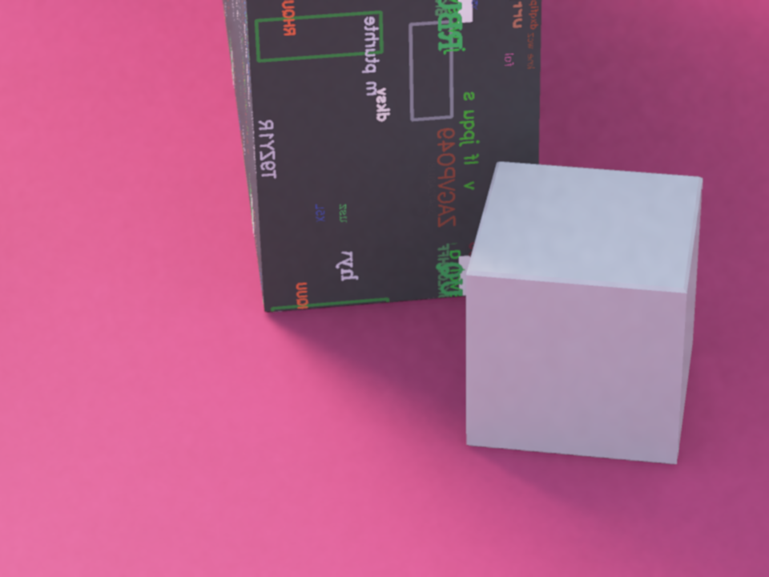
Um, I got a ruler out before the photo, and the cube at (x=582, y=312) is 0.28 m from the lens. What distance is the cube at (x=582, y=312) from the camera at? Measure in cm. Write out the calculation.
Distance from the camera ≈ 28.0 cm (as stated)
So the depth is 28.0 cm.
